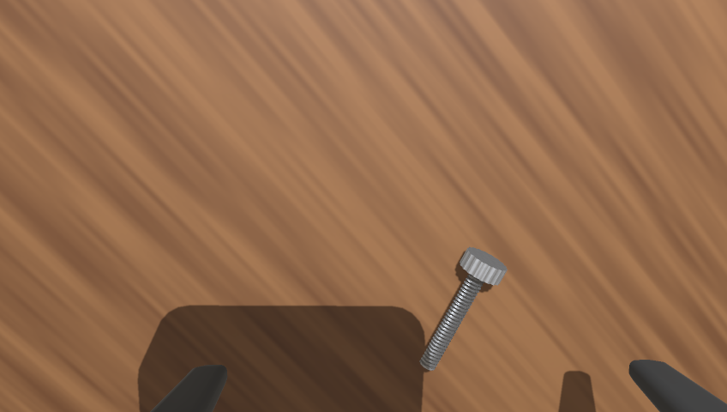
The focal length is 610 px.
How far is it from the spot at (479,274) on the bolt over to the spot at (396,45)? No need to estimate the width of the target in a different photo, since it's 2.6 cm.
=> 5 cm
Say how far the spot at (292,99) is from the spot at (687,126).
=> 8.3 cm
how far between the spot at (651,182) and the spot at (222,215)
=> 9.3 cm
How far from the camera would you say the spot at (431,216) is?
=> 13.4 cm
